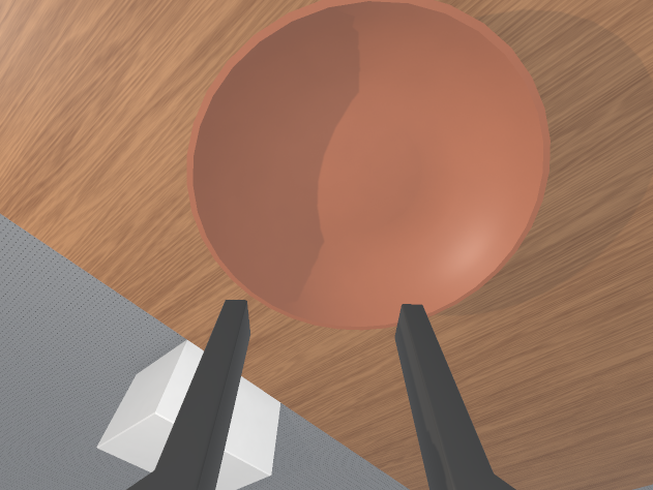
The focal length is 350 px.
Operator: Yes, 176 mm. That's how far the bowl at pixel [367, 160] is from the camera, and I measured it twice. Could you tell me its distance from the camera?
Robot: 176 mm
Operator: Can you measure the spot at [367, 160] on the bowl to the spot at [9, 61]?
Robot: 169 mm
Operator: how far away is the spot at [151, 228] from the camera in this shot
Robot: 203 mm
